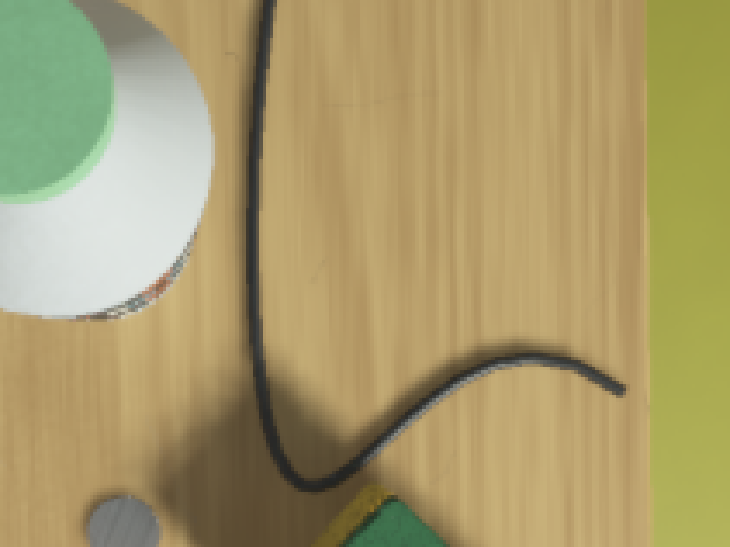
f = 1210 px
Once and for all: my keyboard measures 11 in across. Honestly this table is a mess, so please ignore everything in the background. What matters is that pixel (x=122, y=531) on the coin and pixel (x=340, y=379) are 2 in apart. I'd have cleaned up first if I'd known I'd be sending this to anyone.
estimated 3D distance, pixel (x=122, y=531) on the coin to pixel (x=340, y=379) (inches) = 2
